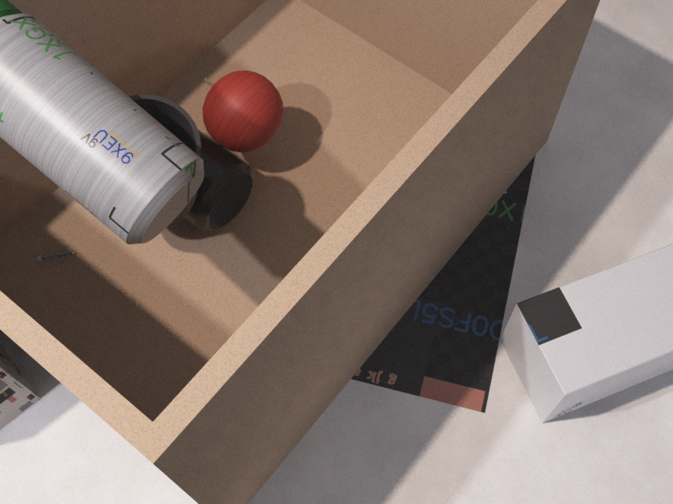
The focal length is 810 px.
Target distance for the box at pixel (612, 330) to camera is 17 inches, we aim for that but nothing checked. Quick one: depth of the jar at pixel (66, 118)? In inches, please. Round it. 17
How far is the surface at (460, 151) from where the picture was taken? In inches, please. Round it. 18
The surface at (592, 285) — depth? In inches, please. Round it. 21
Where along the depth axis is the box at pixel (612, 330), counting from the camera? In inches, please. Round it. 21
